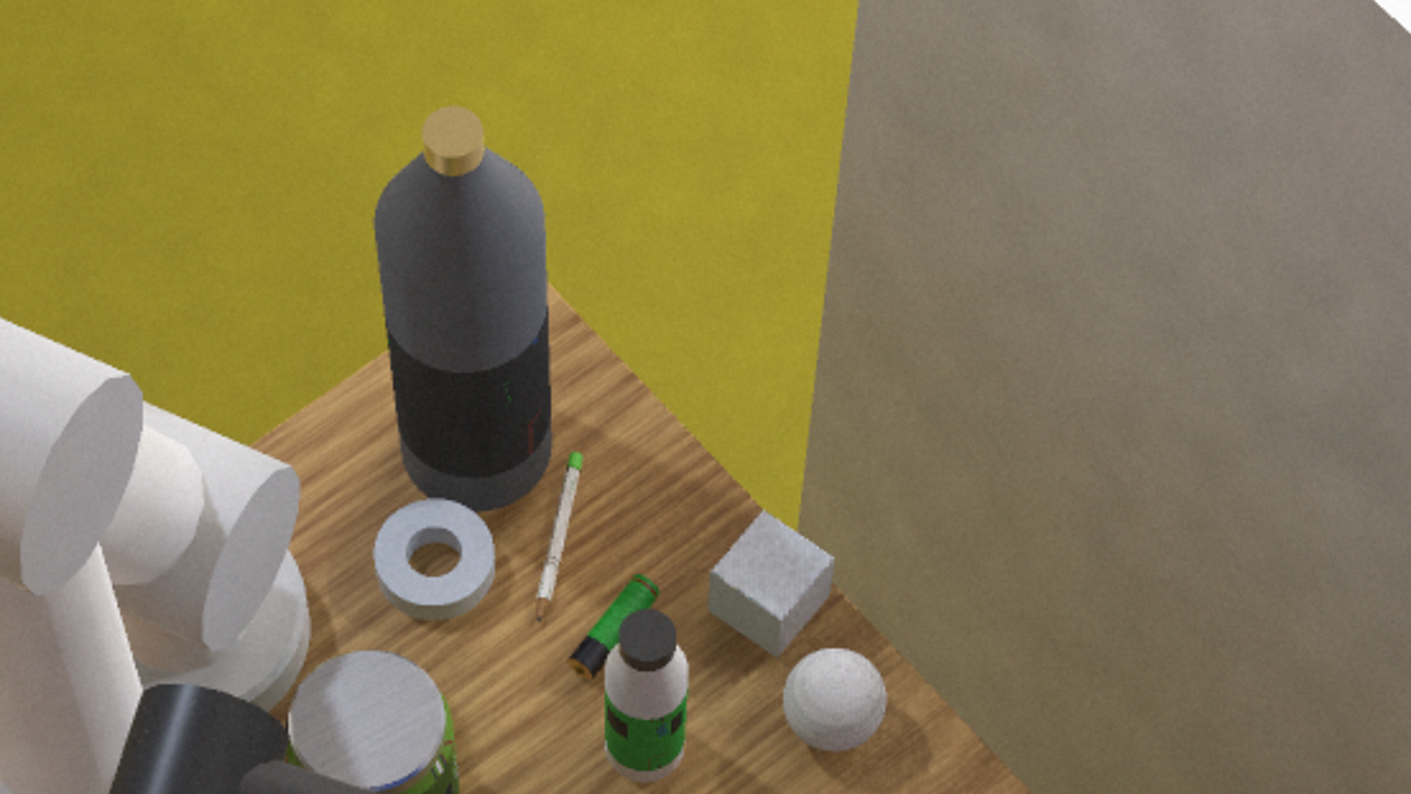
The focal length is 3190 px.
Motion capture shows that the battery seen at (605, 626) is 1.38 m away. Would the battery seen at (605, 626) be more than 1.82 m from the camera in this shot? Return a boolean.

False

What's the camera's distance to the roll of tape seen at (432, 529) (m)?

The scene depth at the roll of tape seen at (432, 529) is 1.4 m.

